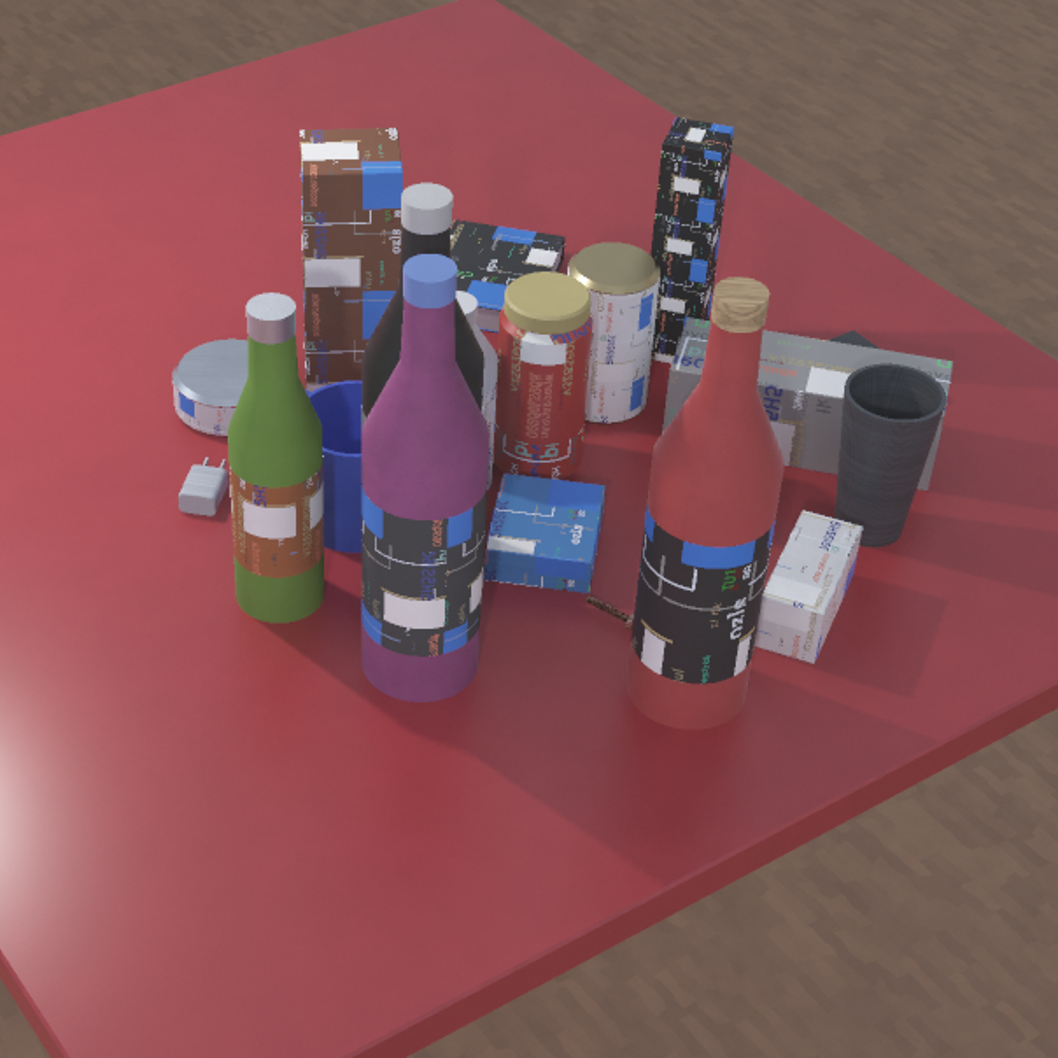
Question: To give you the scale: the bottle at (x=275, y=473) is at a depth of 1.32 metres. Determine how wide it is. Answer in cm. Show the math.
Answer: Depth = 132.0 cm (from the question)
Edge pixels: (230, 459), (321, 456)
Span in pixels = sqrt((321 - 230)^2 + (459 - 456)^2) = 91 px
Focal length ≈ 2090 px
True span = depth * span in pixels / focal length = 132.0 * 91 / 2090 = 5.7 cm
